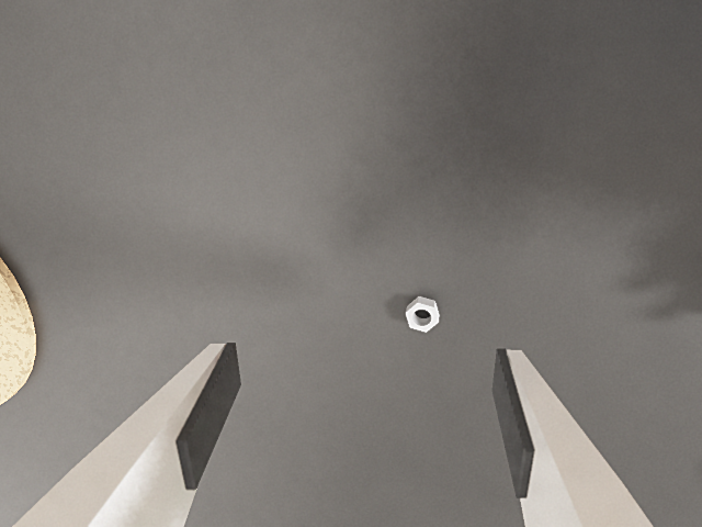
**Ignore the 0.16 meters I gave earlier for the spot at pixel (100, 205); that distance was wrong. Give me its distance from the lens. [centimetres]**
That's 18.8 centimeters.

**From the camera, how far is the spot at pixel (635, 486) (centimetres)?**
Roughly 18.9 centimeters from the viewpoint.

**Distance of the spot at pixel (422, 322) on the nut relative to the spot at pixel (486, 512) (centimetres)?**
Straight line: 8.9 centimeters.

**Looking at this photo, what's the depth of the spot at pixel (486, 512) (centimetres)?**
Roughly 20.8 centimeters.

